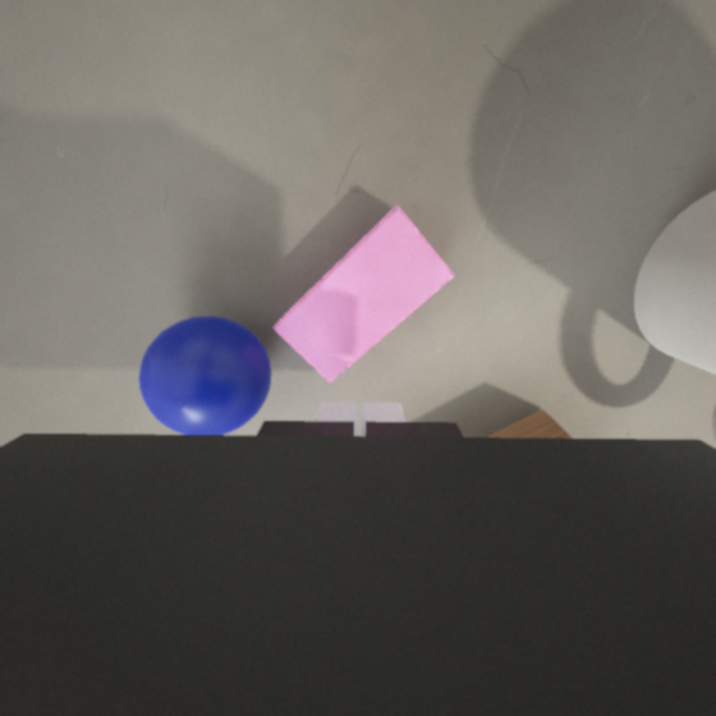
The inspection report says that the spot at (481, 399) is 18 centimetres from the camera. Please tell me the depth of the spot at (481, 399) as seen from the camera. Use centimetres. 18
